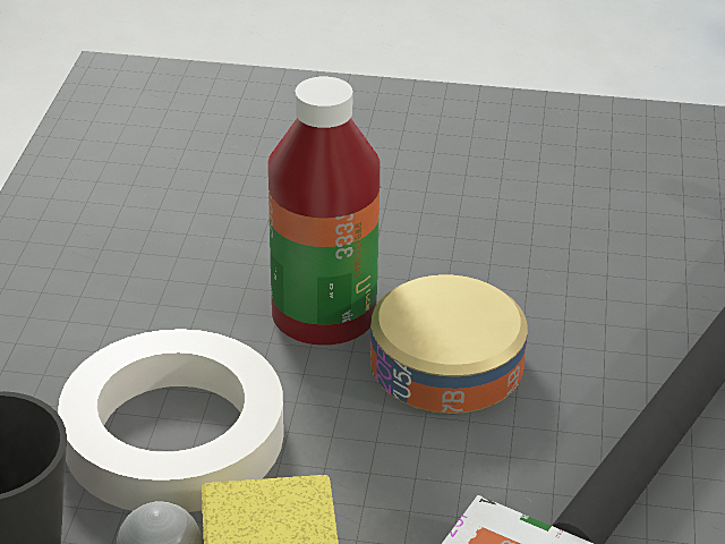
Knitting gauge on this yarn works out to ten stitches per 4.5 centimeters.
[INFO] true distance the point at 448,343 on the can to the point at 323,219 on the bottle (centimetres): 9.3
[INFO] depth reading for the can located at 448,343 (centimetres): 82.5
